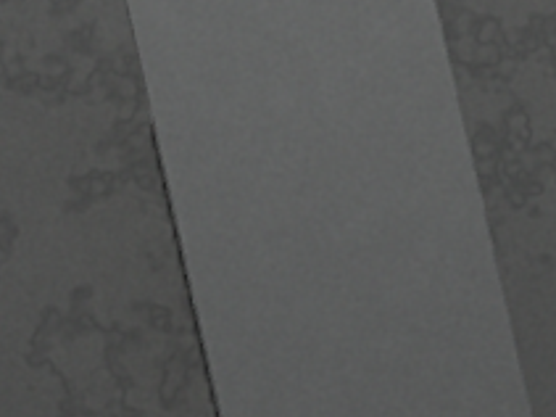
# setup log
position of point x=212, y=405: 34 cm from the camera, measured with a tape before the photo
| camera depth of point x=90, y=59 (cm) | 33 |
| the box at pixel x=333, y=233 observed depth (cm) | 25 |
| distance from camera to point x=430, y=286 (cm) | 25 |
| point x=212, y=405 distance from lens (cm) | 34 |
